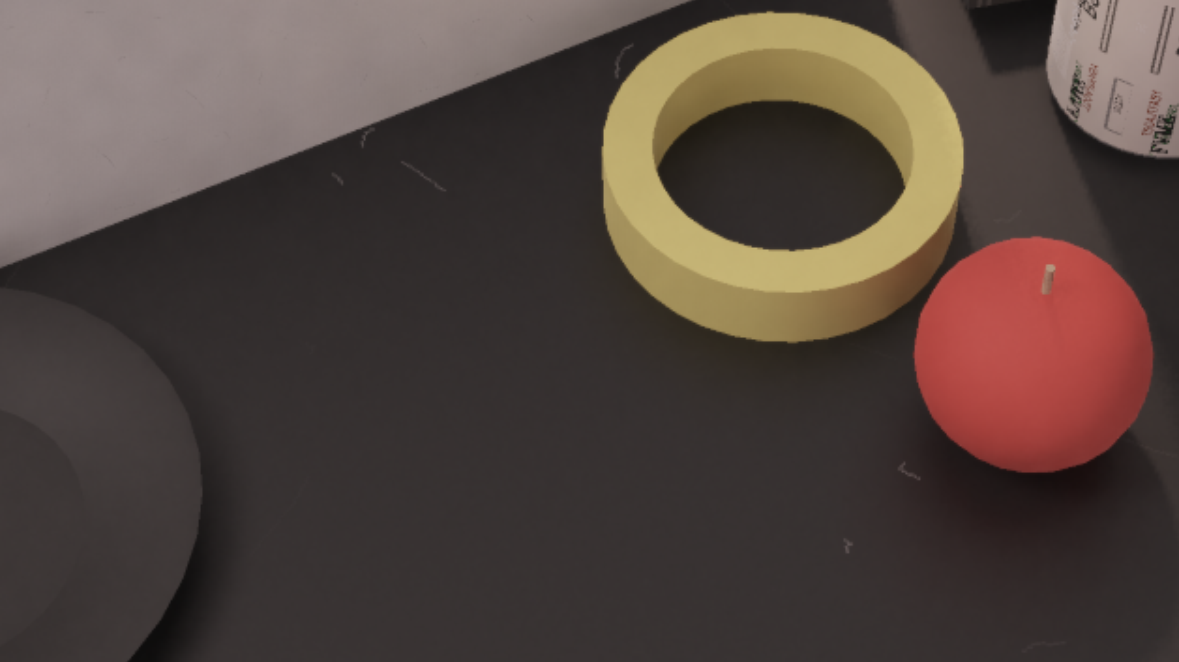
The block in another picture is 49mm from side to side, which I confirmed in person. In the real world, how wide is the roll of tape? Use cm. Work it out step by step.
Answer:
Distance: about 75.7 cm
Endpoints: (604, 177), (960, 177)
Apparent size = 960 - 604 = 356 px
Focal length: about 2630 px
Real size = distance * apparent size / focal length = 75.7 * 356 / 2630 = 10.2 cm
